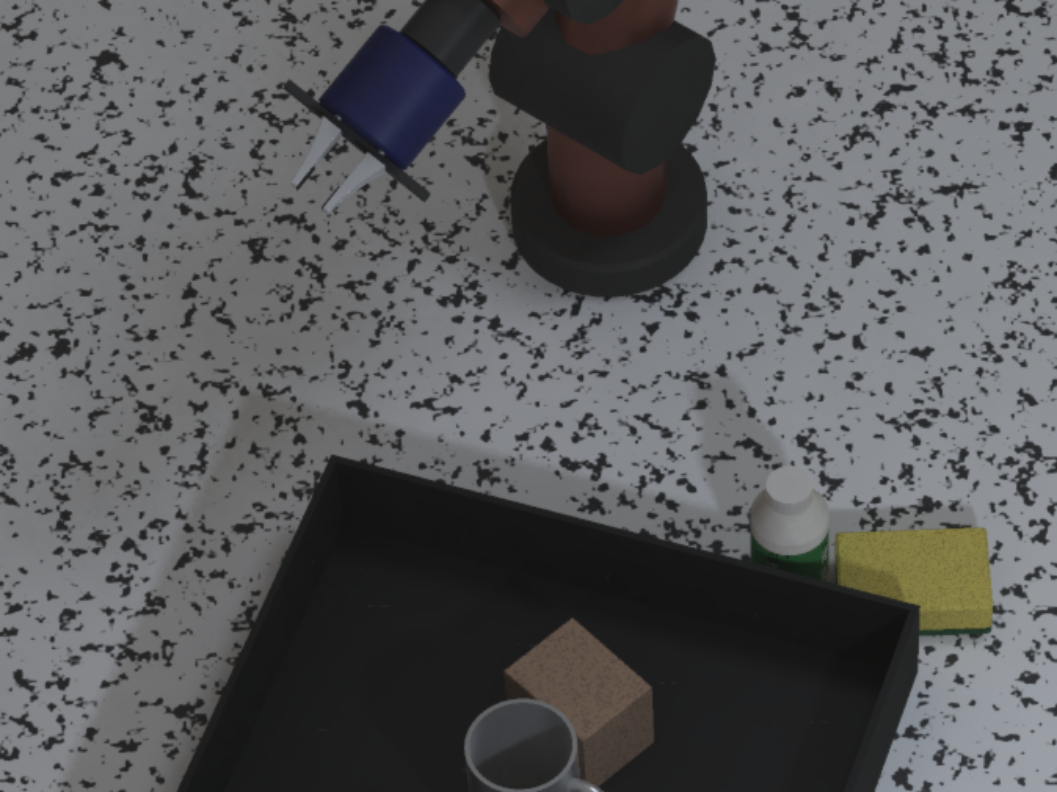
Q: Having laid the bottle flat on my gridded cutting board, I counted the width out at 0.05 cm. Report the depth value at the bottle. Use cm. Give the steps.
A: 0.05 cm can't be right, so I'll go by the picture.
True size ~ 5.0 cm
Edges: (750, 523), (828, 523)
Size in the image = 828 - 750 = 78 px
Focal length ~ 5040 px
Depth = focal length * true size / size in the image = 5040 * 5.0 / 78 = 323.1 cm
